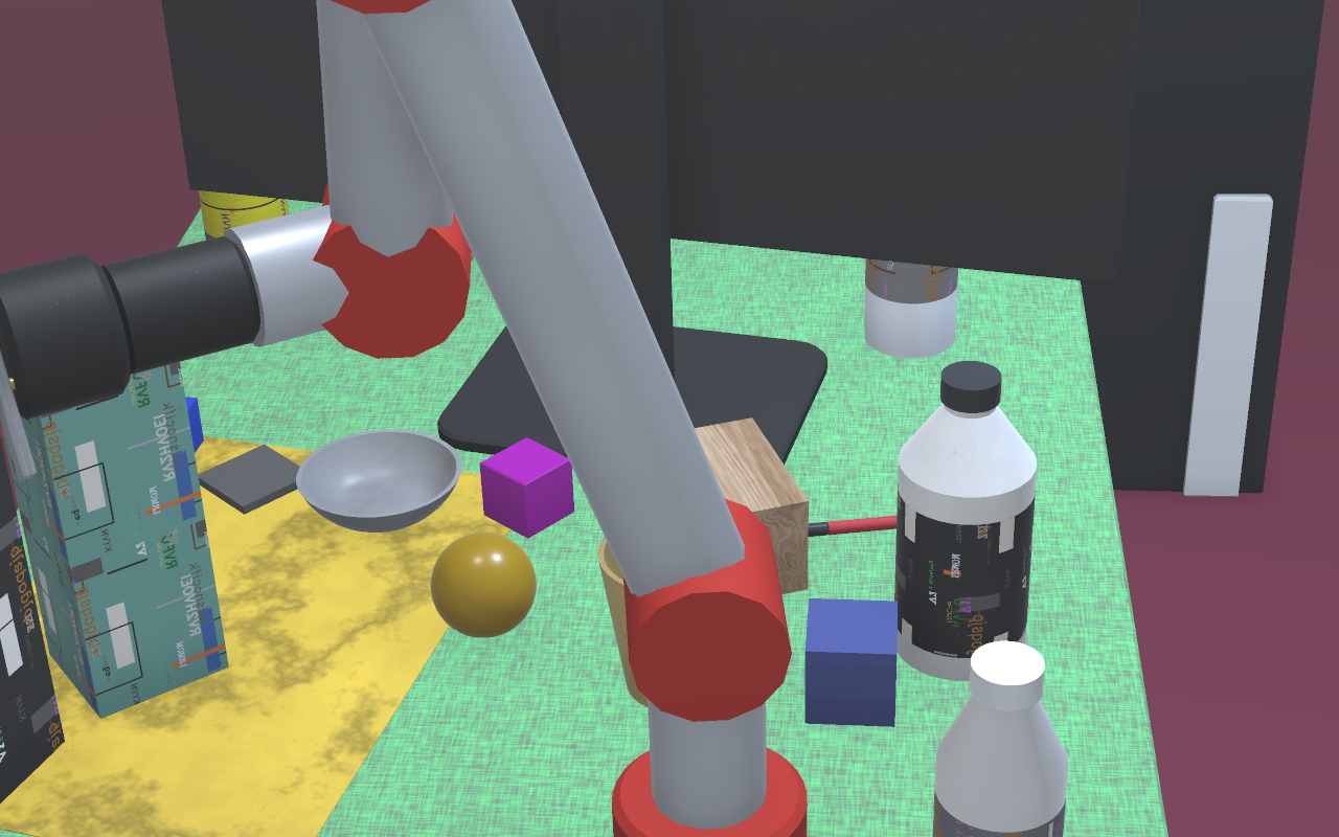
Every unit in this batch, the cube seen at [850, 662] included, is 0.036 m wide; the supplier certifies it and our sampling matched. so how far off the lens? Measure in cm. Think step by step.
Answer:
True size = 3.6 cm (from the question)
Edges: (806, 661), (896, 663)
Size in pixels = sqrt((896 - 806)^2 + (663 - 661)^2) = 90 px
Focal length: about 2250 px
Depth = focal length * true size / size in pixels = 2250 * 3.6 / 90 = 90.0 cm
